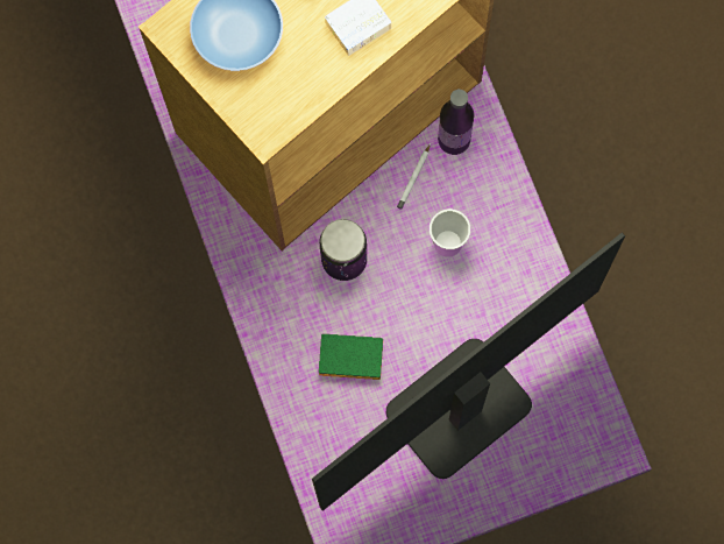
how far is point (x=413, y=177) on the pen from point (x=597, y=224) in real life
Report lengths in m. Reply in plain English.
About 0.96 metres apart.
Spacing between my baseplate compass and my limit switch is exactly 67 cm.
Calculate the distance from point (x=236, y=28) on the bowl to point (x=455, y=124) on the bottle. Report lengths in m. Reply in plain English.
~0.52 metres
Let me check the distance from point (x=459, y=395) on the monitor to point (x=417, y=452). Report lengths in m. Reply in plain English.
Straight line: 0.28 metres.
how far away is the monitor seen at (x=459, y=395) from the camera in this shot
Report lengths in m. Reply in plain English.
About 3.03 metres from the camera.
